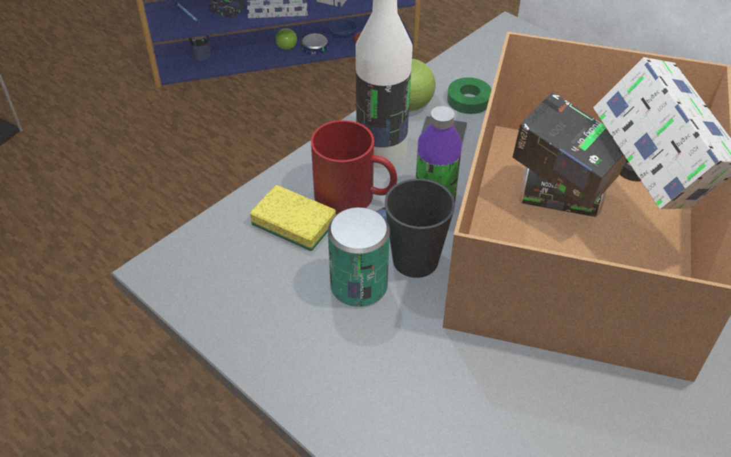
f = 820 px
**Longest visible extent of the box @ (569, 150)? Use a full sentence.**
The overall length of the box @ (569, 150) works out to 0.138 m.

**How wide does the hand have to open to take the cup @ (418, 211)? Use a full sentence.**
The physical width of the cup @ (418, 211) comes out to 0.075 m.

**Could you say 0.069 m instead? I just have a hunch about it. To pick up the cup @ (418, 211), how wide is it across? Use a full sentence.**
The physical width of the cup @ (418, 211) comes out to 0.075 m.

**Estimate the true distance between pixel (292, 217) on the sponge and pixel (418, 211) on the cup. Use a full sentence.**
A straight line from pixel (292, 217) on the sponge to pixel (418, 211) on the cup would be 0.171 m long.

